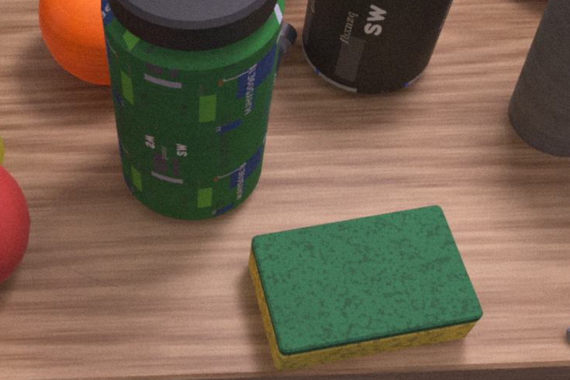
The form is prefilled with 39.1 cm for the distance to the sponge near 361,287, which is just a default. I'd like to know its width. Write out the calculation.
Distance from the camera ≈ 35.9 cm
Endpoints: (353, 219), (377, 353)
Size in the image = √((377 − 353)² + (353 − 219)²) = 136 px
Focal length ≈ 790 px
Real size = distance from the camera × size in the image / focal length = 35.9 × 136 / 790 = 6.2 cm
